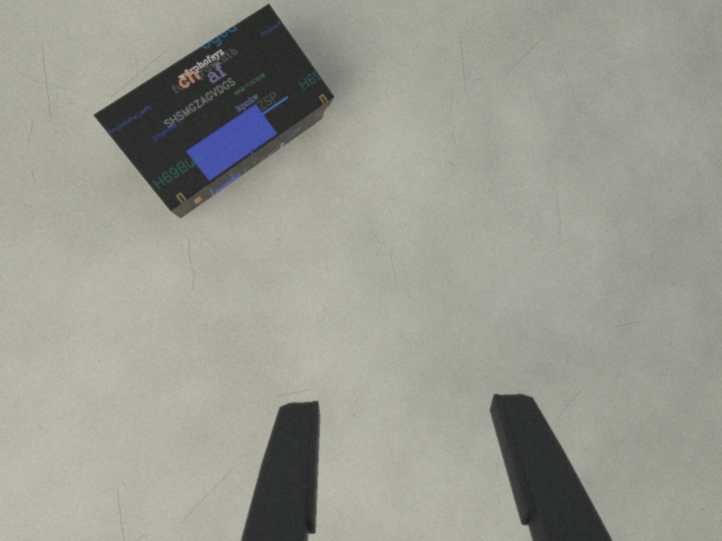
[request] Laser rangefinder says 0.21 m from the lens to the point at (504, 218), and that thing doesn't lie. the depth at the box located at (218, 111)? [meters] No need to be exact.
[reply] 0.15 m
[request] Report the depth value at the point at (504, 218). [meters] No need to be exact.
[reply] 0.21 m
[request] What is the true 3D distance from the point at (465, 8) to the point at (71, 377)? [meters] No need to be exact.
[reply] 0.21 m
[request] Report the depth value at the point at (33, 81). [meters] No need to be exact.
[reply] 0.17 m
